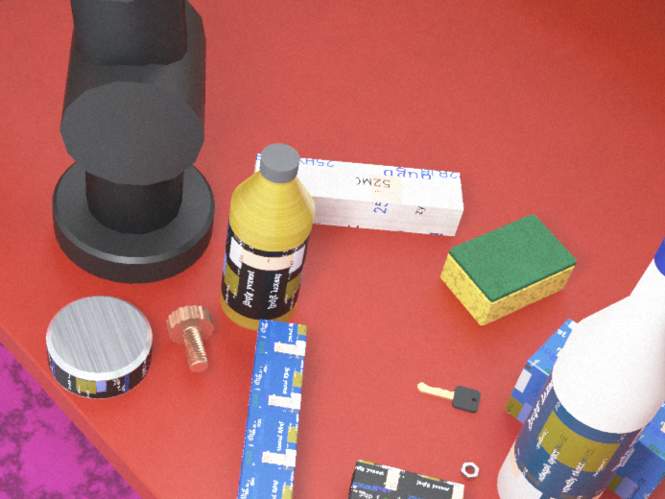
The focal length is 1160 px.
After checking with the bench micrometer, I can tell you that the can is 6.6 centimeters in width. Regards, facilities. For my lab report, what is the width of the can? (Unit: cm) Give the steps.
Physical size ~ 6.6 cm (given)
So the width is 6.6 cm.
